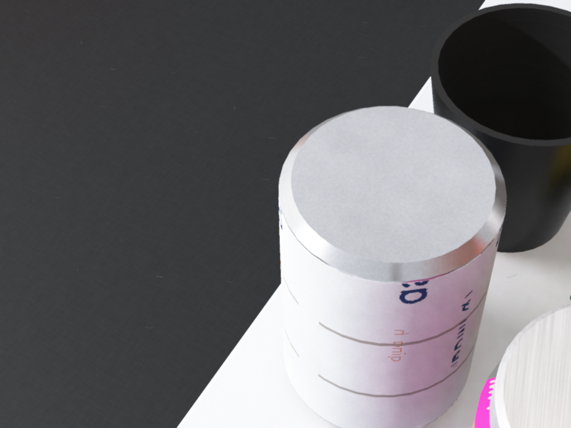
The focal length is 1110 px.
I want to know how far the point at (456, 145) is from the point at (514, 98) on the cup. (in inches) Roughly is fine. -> 5 inches
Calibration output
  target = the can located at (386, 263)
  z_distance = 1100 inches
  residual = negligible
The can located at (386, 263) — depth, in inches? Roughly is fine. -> I think there's been a mix-up: it looks like 13 inches, not 1100 inches.
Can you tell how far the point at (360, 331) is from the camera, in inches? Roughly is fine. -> 14 inches
